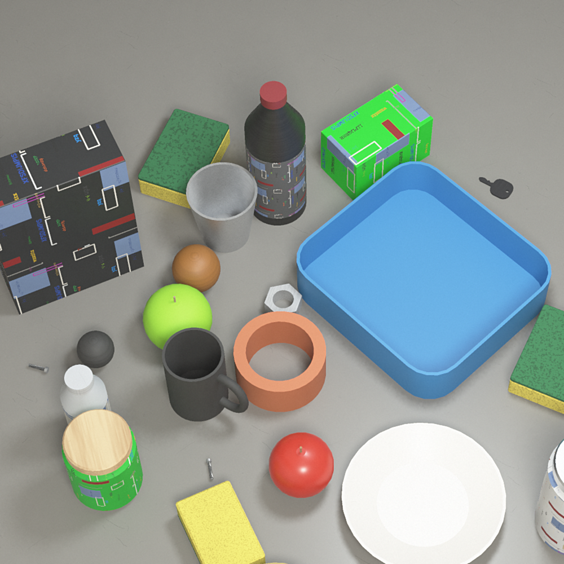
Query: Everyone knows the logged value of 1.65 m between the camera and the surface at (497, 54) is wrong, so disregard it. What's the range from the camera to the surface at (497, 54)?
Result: The depth is 2.03 m.
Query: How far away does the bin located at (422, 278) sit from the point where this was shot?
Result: It's roughly 1.85 m from the lens.
